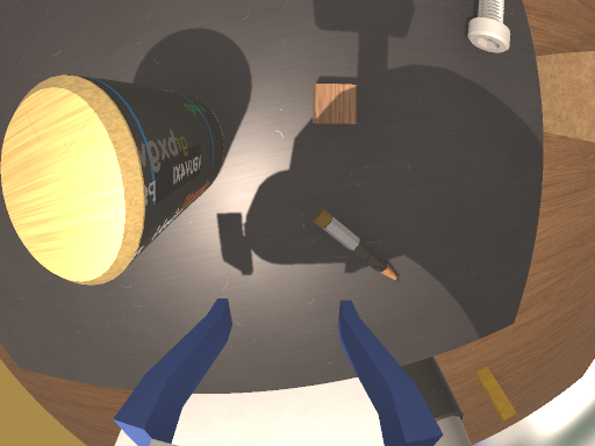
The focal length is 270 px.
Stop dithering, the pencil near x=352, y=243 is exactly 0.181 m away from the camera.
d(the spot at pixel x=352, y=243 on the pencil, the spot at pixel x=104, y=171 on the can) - 0.153 m
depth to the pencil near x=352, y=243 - 0.181 m
